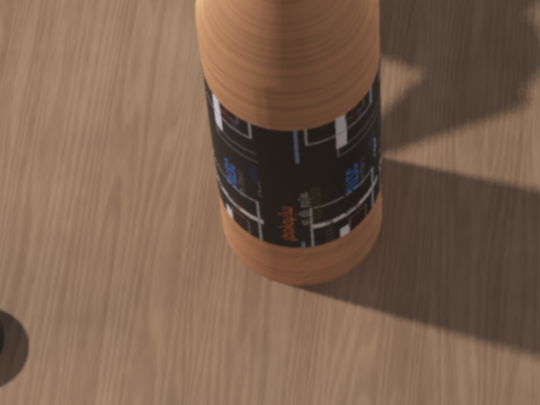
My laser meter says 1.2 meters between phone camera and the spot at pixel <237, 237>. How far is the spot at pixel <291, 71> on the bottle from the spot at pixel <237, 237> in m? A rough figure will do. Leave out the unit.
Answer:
0.17
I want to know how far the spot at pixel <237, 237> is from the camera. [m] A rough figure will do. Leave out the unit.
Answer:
1.2
